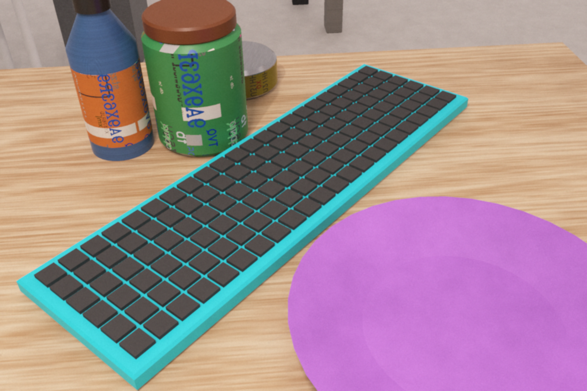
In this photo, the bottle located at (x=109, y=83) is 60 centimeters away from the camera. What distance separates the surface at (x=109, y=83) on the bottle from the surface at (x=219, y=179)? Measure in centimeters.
Roughly 14.7 cm.

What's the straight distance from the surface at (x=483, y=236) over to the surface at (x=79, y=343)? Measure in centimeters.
Roughly 34.9 cm.

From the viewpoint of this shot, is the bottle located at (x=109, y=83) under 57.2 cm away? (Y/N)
N.

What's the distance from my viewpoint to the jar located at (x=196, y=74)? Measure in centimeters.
Roughly 59.3 cm.

